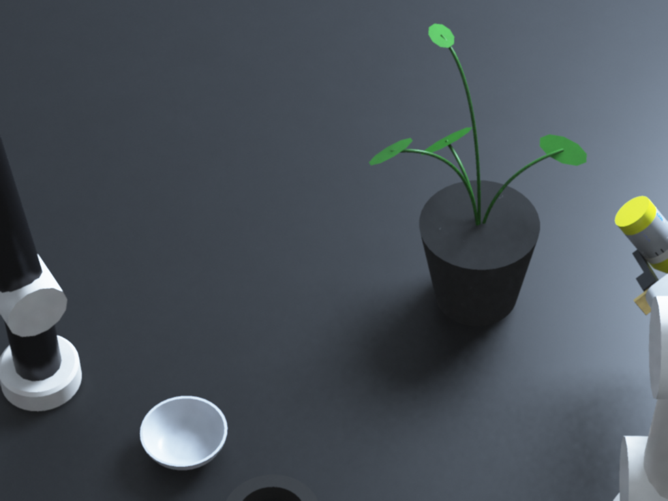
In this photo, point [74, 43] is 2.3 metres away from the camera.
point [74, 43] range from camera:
2.3 metres
